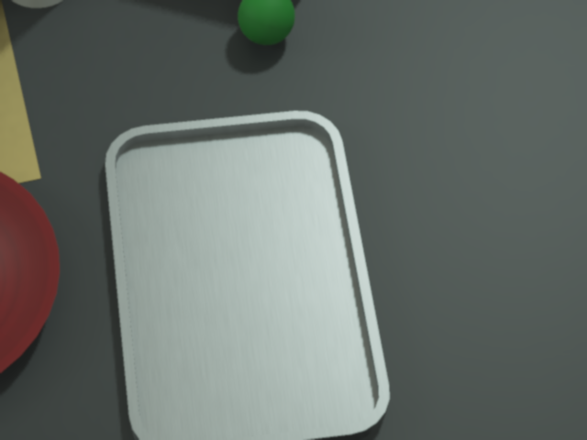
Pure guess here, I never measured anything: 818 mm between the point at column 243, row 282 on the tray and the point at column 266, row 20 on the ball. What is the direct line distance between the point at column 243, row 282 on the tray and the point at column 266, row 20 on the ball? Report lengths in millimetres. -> Roughly 206 mm in a straight line.
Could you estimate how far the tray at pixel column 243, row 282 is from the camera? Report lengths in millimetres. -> 1074 mm.
